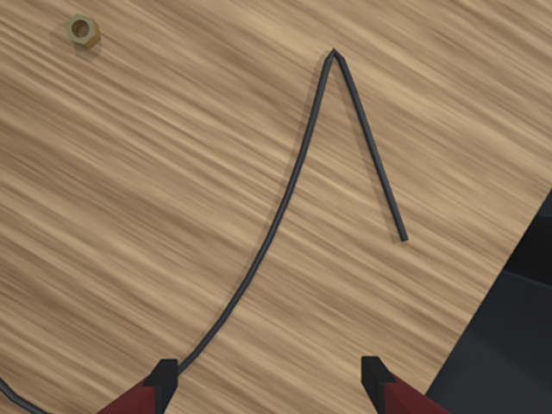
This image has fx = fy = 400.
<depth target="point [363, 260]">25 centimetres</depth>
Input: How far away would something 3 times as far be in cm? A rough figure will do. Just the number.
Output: 75
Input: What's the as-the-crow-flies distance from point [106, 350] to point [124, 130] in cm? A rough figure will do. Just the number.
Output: 14
